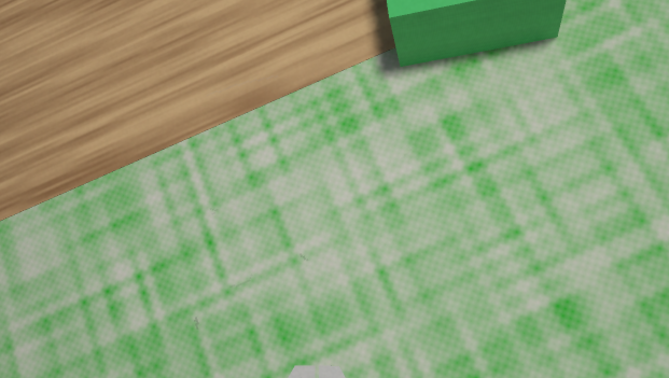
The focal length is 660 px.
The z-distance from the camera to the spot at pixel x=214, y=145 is 0.201 m.
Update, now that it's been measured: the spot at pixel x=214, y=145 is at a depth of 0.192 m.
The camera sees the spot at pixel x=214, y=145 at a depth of 0.192 m.
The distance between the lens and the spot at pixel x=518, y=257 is 0.166 m.
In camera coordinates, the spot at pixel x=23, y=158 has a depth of 0.204 m.
